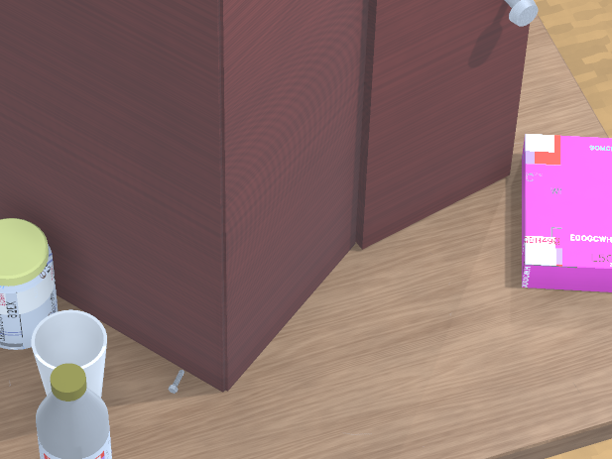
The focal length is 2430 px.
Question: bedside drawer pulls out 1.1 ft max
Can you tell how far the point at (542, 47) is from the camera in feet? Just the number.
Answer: 8.3

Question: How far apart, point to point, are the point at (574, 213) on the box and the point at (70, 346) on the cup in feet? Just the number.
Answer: 1.7

